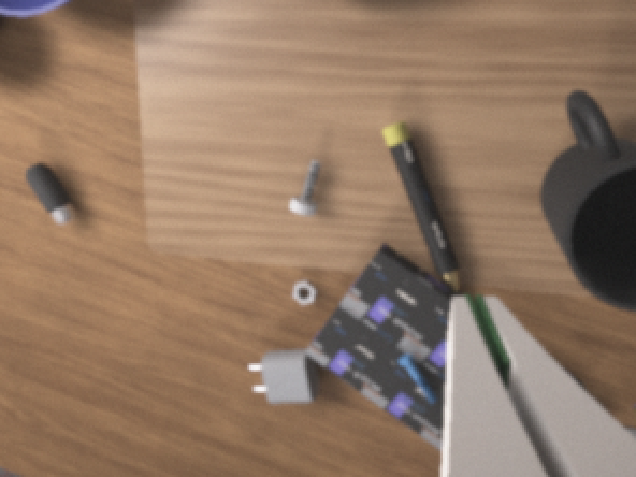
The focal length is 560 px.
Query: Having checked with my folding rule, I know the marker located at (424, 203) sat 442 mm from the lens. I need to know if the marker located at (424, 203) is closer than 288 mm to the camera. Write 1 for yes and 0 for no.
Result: 0
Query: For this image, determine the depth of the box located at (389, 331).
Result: 474 mm
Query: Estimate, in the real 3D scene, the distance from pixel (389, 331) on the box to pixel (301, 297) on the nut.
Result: 86 mm
